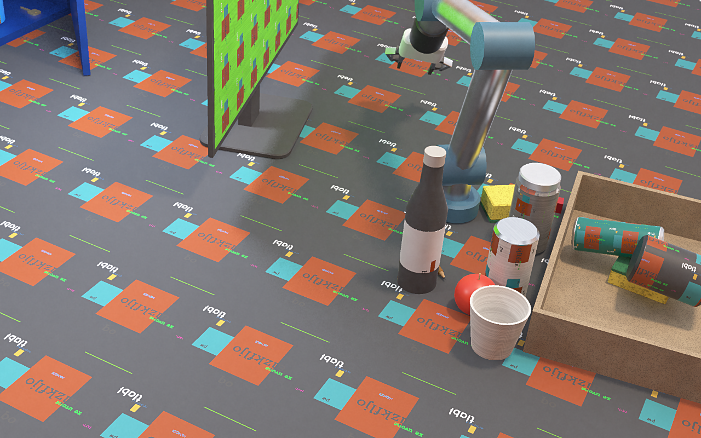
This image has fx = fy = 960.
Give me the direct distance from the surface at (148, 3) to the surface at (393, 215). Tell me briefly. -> It's about 3.2 feet.
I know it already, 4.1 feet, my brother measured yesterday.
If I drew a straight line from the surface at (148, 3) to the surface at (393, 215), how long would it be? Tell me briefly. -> 4.1 feet
